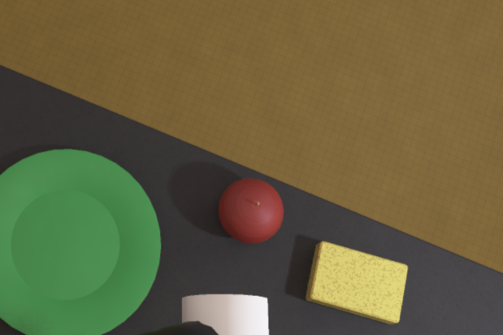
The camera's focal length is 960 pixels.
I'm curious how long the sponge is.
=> 11.2 centimetres.
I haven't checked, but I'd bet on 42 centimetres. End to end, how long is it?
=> 11.2 centimetres.
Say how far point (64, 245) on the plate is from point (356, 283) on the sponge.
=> 34.9 centimetres.
